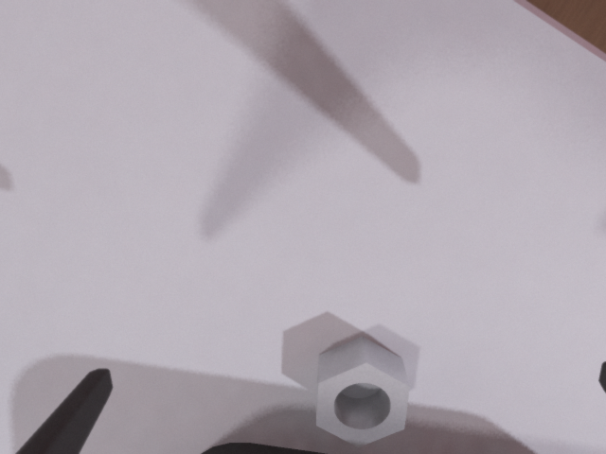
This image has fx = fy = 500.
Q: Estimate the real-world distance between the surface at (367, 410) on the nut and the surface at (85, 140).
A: 111 millimetres
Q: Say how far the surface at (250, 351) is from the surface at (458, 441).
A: 75 millimetres
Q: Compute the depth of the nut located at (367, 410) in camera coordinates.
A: 153 millimetres
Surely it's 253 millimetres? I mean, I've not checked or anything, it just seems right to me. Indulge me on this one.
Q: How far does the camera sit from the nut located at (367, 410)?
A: 153 millimetres
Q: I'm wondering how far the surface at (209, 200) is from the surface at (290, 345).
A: 51 millimetres
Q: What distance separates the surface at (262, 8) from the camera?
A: 120 millimetres
